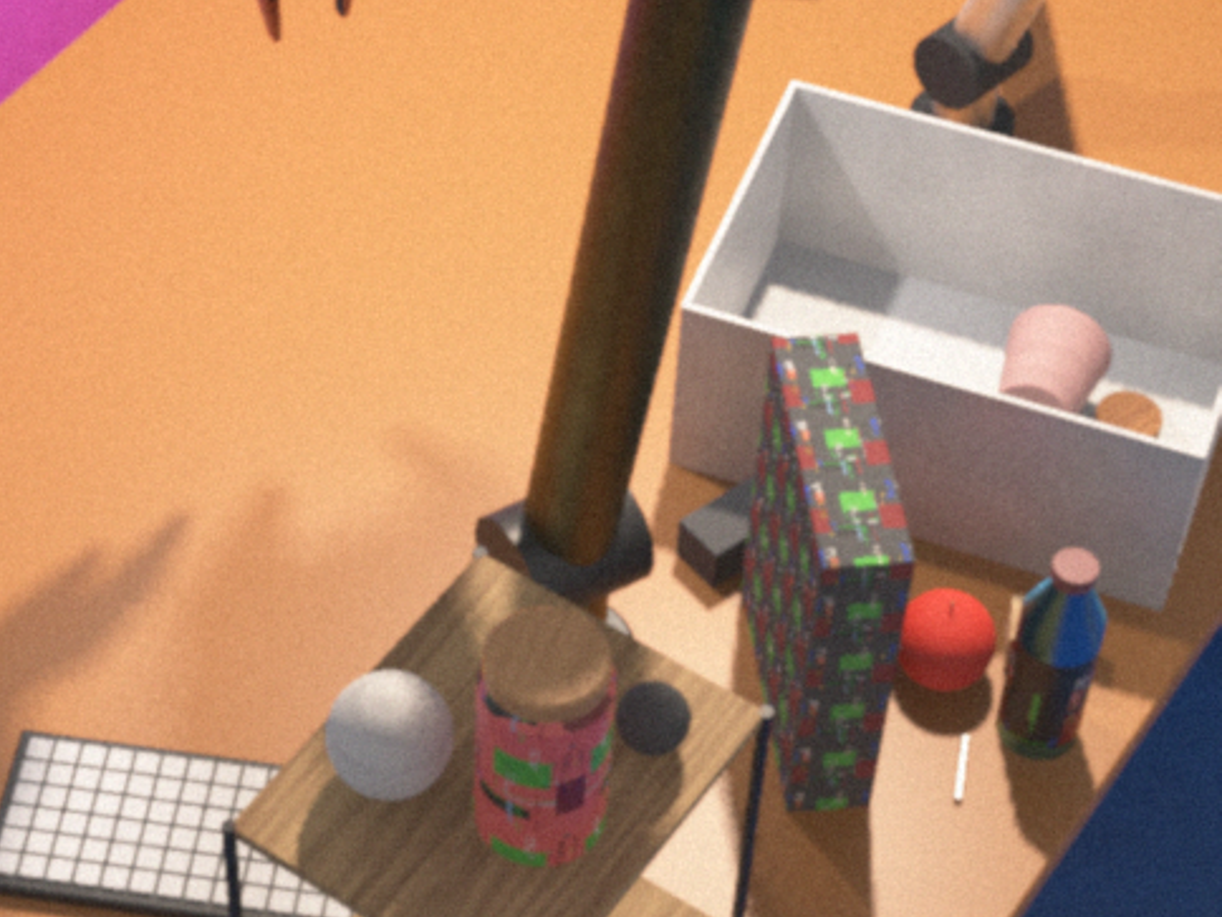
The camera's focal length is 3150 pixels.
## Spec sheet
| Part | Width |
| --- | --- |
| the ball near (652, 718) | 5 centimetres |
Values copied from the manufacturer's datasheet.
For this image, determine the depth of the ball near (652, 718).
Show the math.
Physical span: about 5.0 cm (your figure)
Edge pixels: (628, 692), (679, 744)
Span in pixels = sqrt((679 - 628)^2 + (744 - 692)^2) = 73 px
Depth = focal length * physical span / span in pixels = 3150 * 5.0 / 73 = 215.8 cm
